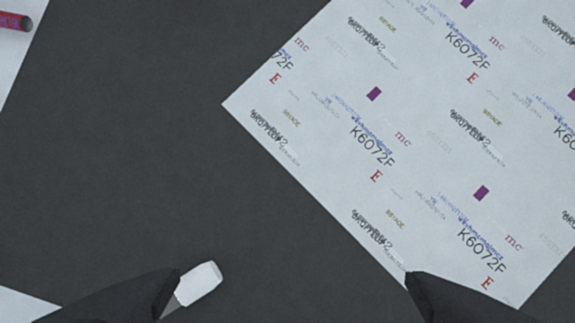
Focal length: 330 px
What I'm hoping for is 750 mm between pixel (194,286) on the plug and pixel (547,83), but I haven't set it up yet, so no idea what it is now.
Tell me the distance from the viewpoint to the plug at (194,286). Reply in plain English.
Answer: Close to 186 mm.
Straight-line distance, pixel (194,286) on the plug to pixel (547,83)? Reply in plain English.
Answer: ~246 mm
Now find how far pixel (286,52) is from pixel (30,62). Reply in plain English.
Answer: Just about 167 mm.
